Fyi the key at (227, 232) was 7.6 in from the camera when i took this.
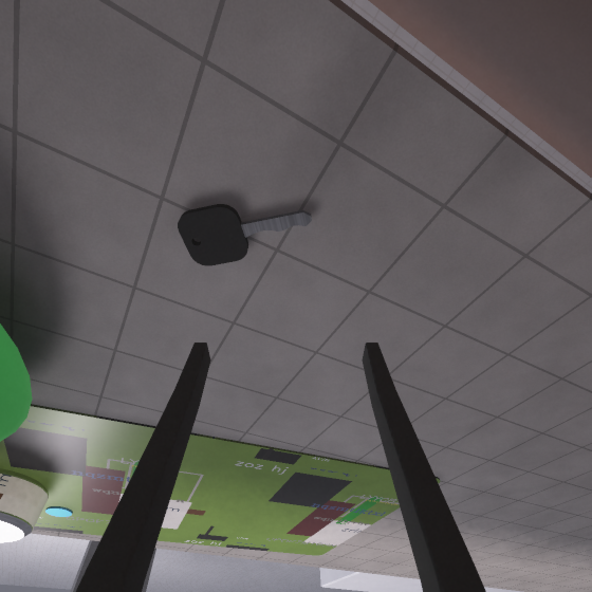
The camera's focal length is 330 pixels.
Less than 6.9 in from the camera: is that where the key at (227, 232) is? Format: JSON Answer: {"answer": false}
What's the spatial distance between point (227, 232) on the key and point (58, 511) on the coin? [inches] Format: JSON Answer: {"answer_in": 20.4}
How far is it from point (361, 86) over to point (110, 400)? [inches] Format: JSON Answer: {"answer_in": 12.4}
